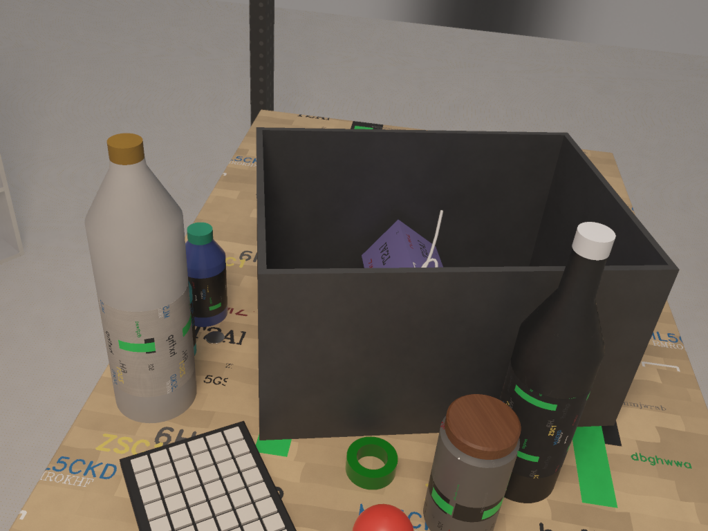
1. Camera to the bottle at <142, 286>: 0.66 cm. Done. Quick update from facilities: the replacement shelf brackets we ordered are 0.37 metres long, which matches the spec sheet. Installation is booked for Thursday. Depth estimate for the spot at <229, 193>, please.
1.163 metres
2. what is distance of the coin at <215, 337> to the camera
0.876 metres
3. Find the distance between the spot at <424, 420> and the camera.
0.766 metres
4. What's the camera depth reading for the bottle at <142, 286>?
Roughly 0.656 metres. The 0.66 cm figure must have the wrong number or unit.
